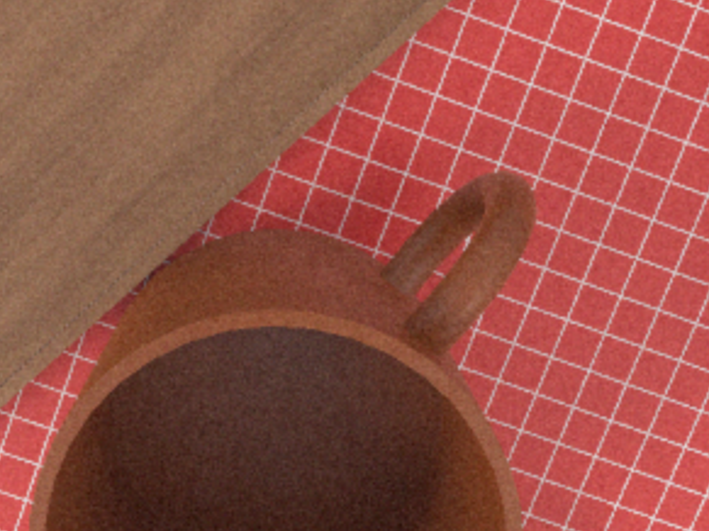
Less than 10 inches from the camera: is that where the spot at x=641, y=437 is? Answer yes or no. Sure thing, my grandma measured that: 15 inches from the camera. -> No
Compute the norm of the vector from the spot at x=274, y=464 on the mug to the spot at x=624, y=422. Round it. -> ~4 inches
